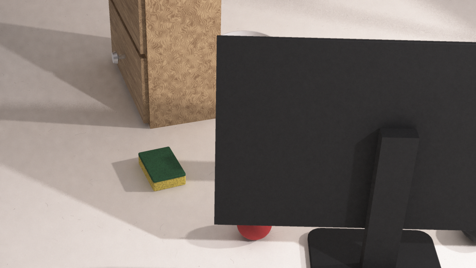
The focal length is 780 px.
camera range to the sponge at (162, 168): 1.5m.
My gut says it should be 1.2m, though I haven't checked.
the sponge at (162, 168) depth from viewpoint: 1.5m.
